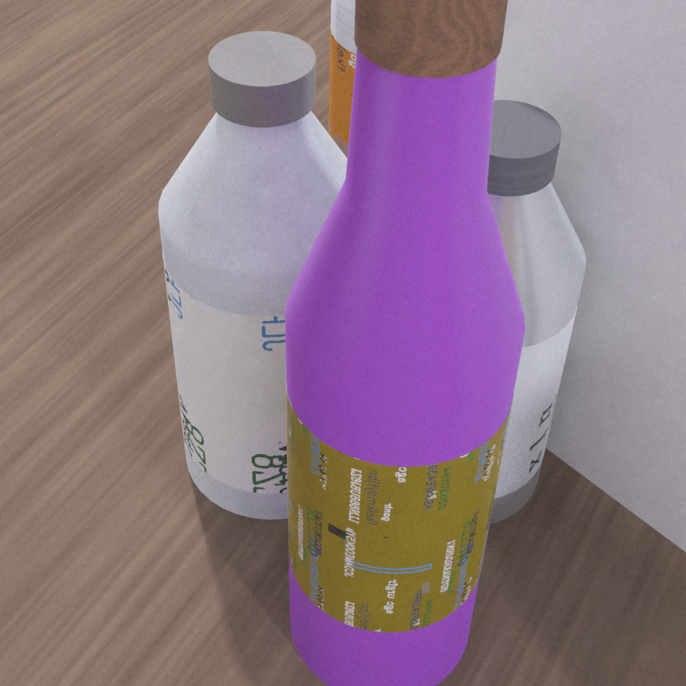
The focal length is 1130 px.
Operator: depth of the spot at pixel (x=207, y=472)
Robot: 15.8 inches.
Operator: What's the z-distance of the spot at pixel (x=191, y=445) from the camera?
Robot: 15.8 inches.
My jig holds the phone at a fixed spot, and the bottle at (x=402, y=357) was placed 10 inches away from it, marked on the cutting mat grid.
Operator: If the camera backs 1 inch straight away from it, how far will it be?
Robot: 11 inches.
